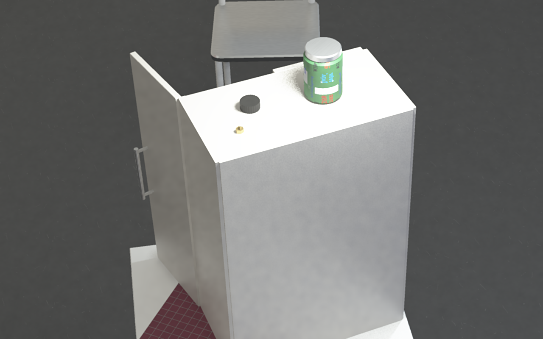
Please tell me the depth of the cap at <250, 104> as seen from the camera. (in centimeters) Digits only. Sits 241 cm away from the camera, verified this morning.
241

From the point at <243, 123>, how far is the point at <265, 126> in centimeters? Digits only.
5

